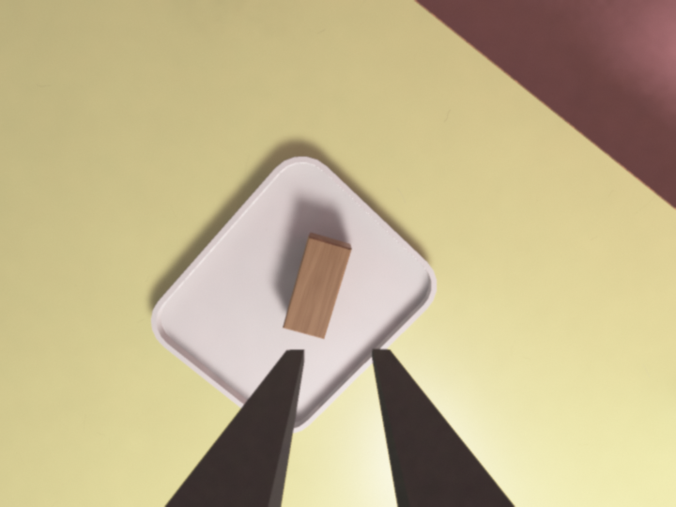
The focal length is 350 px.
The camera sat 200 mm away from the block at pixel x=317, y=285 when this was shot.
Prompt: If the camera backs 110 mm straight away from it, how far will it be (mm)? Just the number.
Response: 310

